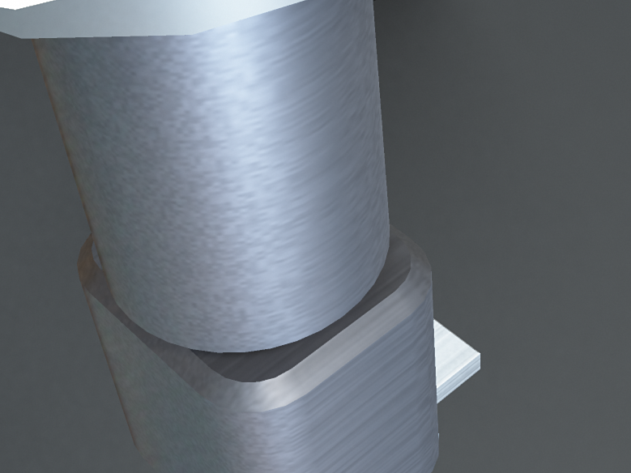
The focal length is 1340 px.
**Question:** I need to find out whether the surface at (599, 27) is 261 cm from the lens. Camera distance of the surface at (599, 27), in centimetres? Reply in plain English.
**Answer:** 217.5 centimetres from the camera.

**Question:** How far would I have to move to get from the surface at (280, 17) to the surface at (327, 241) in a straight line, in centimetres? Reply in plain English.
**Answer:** approx 4.1 centimetres

